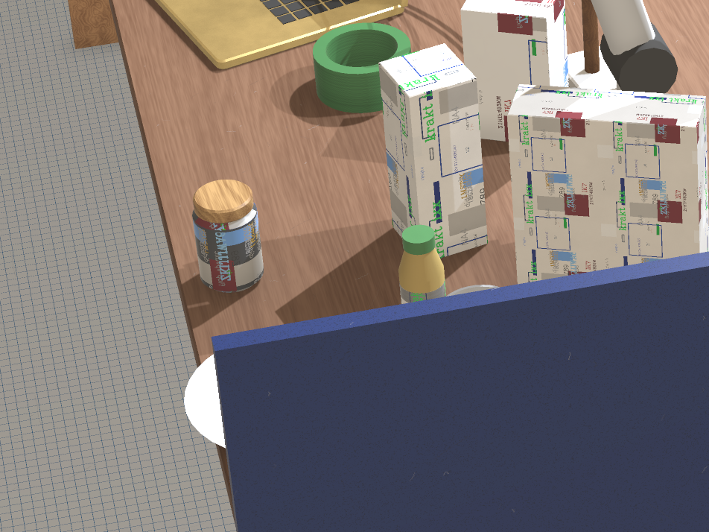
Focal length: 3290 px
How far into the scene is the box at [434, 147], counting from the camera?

roughly 3.13 meters

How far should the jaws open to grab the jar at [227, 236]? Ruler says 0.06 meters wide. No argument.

0.06 meters

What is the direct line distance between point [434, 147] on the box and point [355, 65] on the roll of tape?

roughly 0.38 meters

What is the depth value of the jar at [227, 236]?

roughly 3.07 meters

